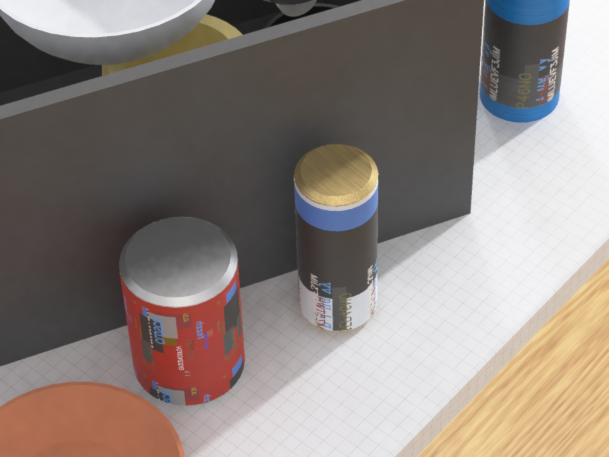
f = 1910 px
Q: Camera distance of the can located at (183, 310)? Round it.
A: 117 cm
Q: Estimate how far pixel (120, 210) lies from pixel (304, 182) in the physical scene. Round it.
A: 12 cm
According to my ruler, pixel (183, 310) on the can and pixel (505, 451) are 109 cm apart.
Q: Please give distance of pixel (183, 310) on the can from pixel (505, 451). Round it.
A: 109 cm
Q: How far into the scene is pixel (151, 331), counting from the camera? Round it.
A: 119 cm
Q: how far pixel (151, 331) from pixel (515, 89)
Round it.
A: 36 cm
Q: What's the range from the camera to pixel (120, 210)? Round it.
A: 121 cm
